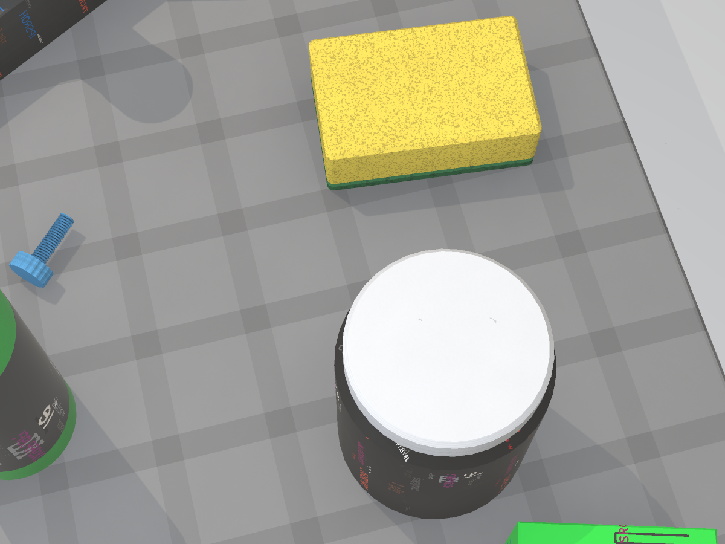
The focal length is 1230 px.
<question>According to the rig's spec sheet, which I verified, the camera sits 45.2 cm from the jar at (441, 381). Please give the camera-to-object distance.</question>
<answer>45.2 cm</answer>
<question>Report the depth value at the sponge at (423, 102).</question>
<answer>roughly 59.1 cm</answer>
